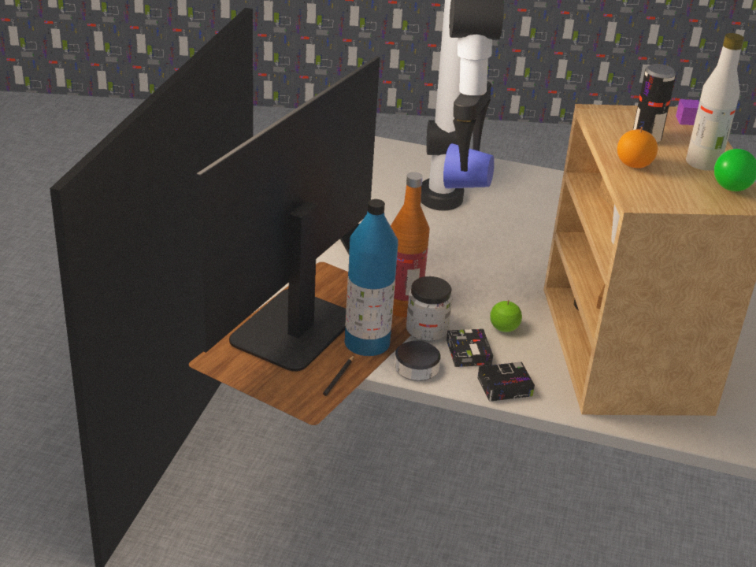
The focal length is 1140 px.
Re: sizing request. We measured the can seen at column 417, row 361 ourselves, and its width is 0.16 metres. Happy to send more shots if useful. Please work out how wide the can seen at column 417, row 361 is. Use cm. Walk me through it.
True size = 16.0 cm (as stated)
So the width is 16.0 cm.
